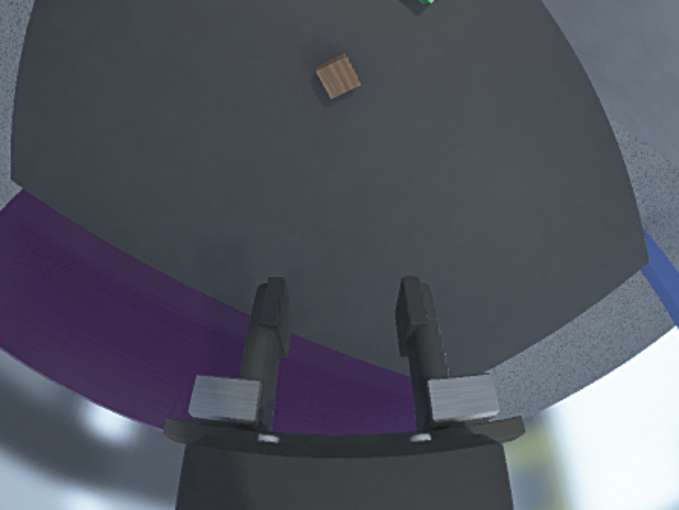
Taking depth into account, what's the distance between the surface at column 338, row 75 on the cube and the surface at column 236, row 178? About 19.3 cm.
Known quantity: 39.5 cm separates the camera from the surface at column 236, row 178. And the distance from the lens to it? 39.5 cm.
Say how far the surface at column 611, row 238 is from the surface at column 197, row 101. About 73.7 cm.
